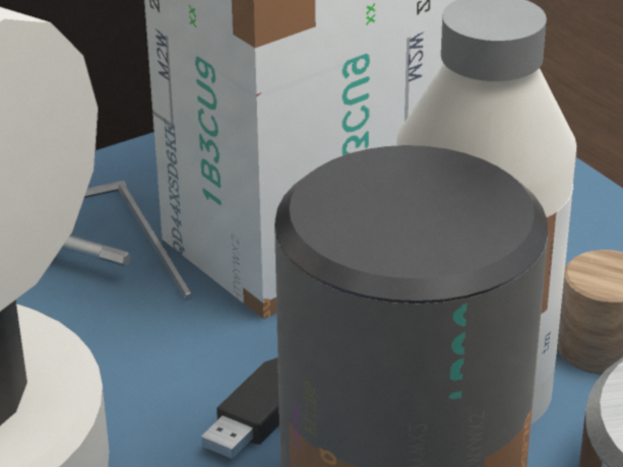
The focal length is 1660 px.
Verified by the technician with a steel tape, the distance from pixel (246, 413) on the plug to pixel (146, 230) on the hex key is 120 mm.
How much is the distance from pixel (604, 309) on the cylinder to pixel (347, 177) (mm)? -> 124 mm
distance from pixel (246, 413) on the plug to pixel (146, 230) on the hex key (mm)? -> 120 mm, as you mentioned.
